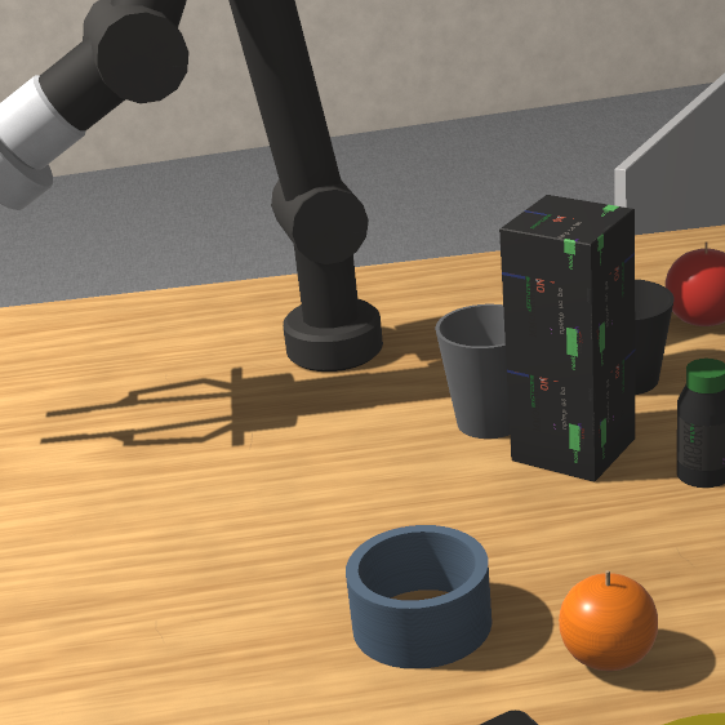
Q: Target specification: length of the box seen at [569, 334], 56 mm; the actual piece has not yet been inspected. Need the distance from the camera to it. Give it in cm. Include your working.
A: Actual span ≈ 20.6 cm
Edge pixels: (566, 198), (566, 474)
Span in pixels = 474 − 198 = 276 px
Focal length ≈ 1510 px
Distance from the camera = focal length × actual span / span in pixels = 1510 × 20.6 / 276 = 112.7 cm
